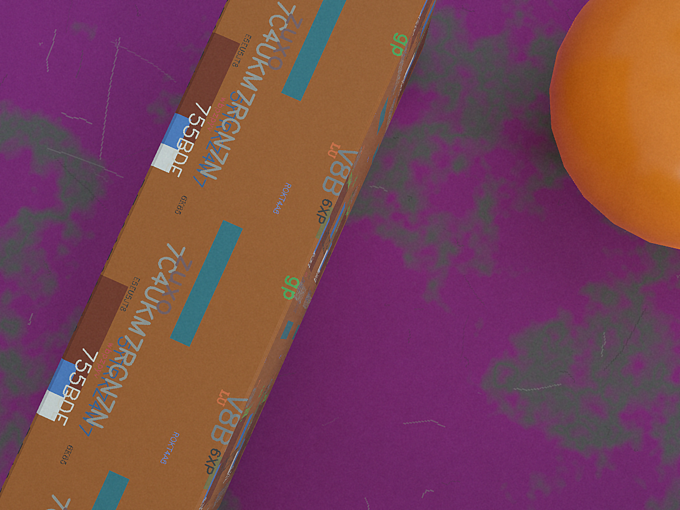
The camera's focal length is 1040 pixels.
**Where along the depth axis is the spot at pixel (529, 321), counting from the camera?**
Approximately 30.5 cm.

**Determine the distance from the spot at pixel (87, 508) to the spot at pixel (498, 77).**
Approximately 17.4 cm.

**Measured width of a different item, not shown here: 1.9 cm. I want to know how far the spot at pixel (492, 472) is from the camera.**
Approximately 30.1 cm.

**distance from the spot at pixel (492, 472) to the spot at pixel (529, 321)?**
Approximately 4.5 cm.

